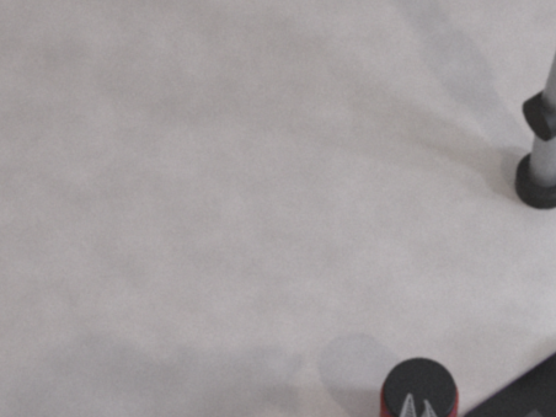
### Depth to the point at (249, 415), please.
1.97 metres

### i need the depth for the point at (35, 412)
1.99 metres

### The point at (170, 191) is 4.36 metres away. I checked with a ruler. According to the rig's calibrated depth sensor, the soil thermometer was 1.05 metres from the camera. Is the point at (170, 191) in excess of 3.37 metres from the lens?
yep

